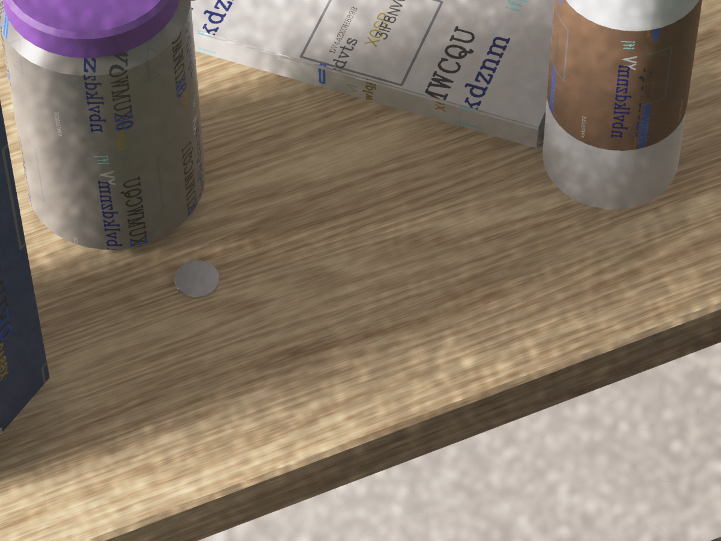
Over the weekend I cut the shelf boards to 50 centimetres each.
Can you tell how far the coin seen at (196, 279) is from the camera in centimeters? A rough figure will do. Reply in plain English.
Relative to the camera, the coin seen at (196, 279) sits at a depth of 111 centimetres.
